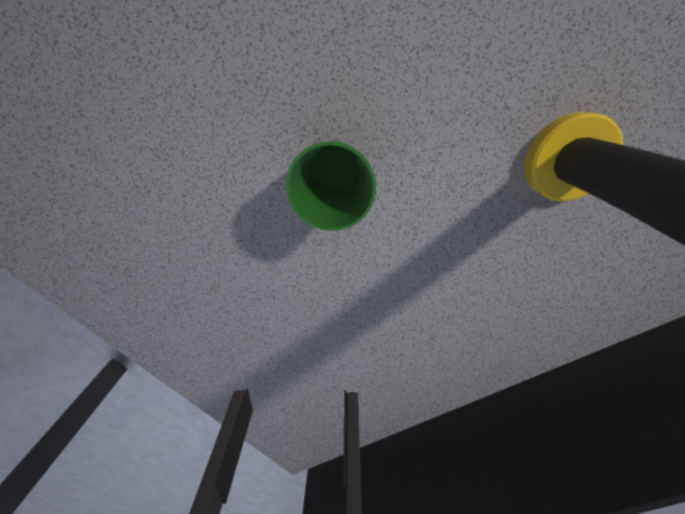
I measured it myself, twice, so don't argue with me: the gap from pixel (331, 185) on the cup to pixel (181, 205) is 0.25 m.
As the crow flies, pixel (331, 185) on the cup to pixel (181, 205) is 0.25 m.
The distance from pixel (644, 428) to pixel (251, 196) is 0.81 m.
